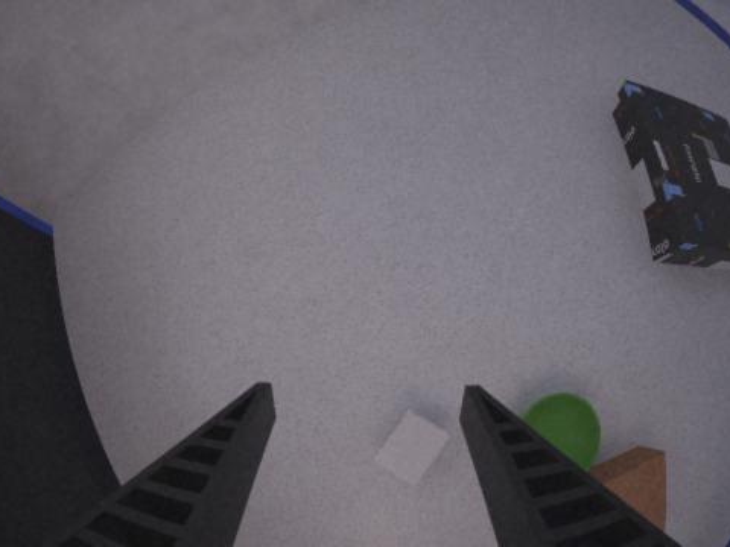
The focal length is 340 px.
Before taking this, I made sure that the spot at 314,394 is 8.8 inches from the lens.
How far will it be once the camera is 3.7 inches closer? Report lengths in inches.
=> 5.1 inches
